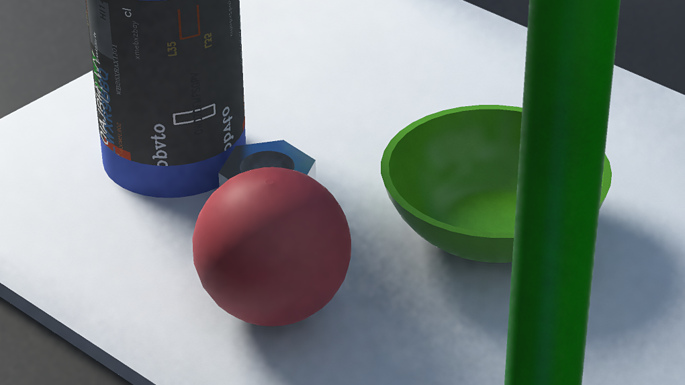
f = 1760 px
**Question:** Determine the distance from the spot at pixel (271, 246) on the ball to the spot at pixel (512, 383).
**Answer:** Roughly 15.3 cm.

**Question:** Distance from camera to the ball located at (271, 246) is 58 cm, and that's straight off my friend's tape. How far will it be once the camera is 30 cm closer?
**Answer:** 28 cm.

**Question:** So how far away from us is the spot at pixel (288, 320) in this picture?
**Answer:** Roughly 59.8 cm.

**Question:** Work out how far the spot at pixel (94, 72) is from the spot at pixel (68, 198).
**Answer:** Roughly 5 cm.

